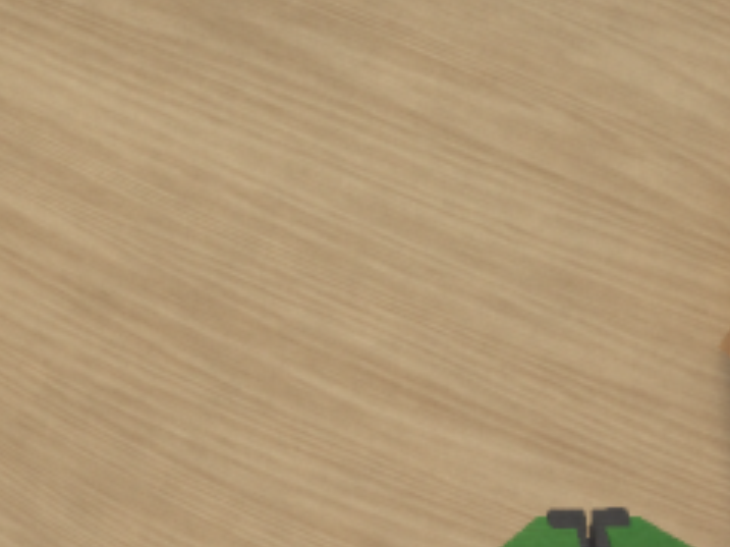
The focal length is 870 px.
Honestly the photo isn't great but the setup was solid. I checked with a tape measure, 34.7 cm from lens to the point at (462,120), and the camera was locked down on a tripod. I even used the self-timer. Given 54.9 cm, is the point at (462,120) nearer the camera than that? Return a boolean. true
